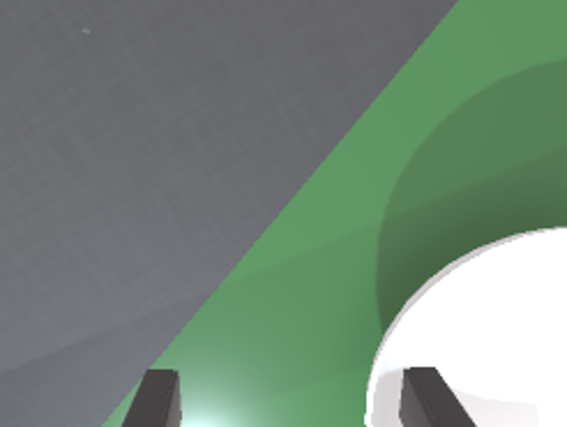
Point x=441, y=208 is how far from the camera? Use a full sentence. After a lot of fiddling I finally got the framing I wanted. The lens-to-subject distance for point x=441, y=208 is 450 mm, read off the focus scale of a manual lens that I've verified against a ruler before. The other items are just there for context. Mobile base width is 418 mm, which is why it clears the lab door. Point x=441, y=208 is at a depth of 450 mm.
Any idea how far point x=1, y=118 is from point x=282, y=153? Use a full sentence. The 3D distance between point x=1, y=118 and point x=282, y=153 comes to 203 mm.
